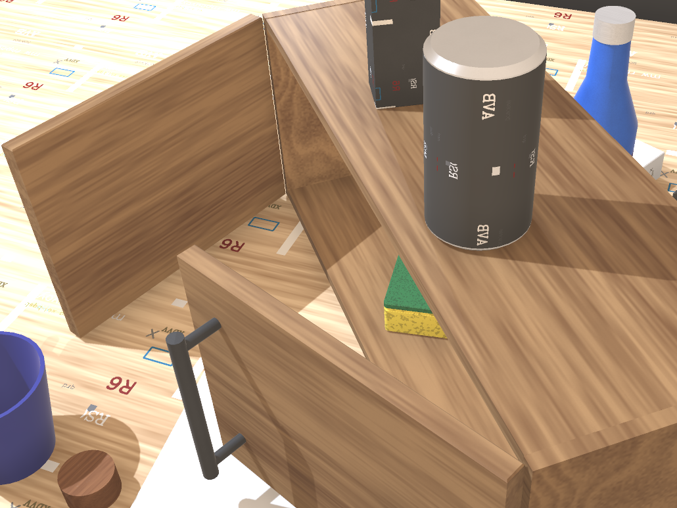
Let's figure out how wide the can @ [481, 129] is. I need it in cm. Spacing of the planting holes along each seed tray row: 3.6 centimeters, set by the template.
6.4 centimeters.
